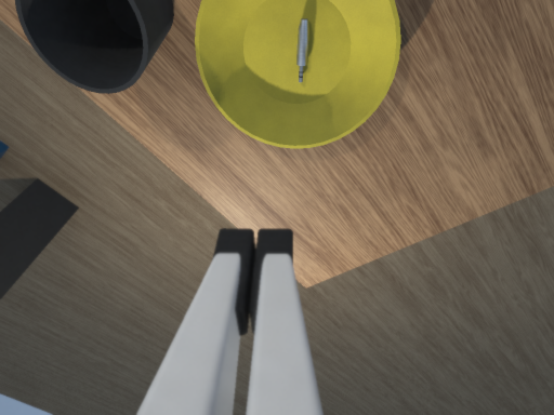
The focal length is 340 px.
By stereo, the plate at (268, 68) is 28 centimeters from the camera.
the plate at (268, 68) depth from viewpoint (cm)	28
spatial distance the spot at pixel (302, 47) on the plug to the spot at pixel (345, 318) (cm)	196.5
